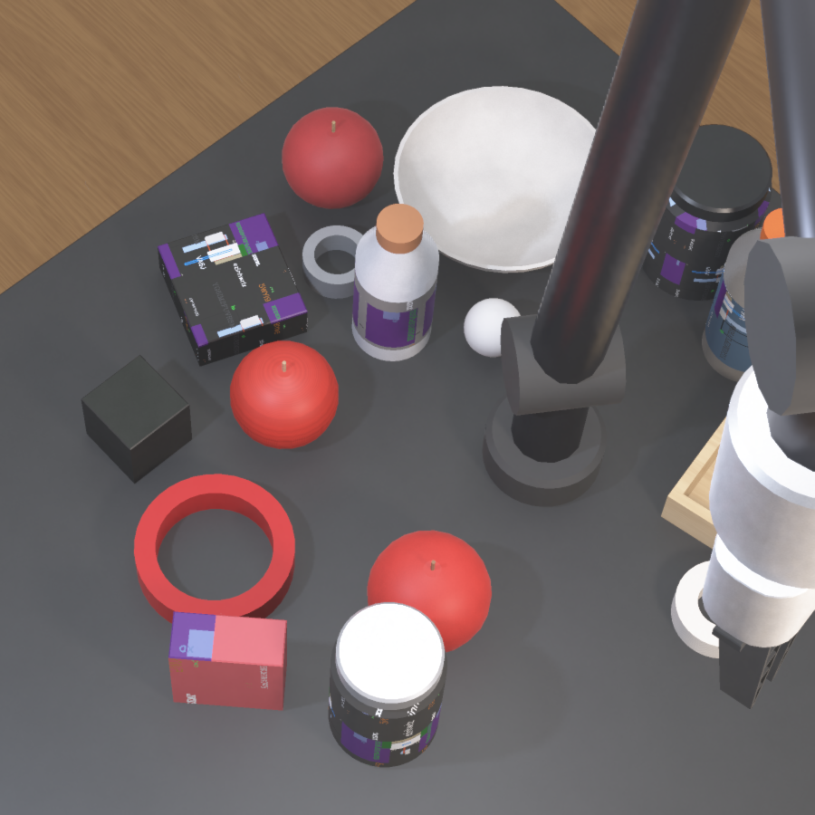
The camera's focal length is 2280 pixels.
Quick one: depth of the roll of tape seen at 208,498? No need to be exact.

It's 149 cm away.

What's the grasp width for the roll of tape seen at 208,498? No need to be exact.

I'd put it at 10 cm.

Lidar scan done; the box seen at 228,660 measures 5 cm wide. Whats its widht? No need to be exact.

5 cm

